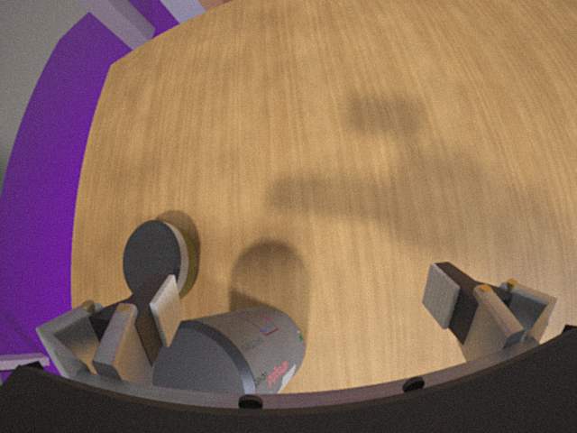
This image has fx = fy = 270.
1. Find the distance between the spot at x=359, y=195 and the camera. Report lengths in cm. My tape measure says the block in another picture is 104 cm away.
23 cm
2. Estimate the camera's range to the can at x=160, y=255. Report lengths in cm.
24 cm
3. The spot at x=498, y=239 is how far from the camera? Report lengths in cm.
19 cm
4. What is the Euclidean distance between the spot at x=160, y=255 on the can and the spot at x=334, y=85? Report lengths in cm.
24 cm
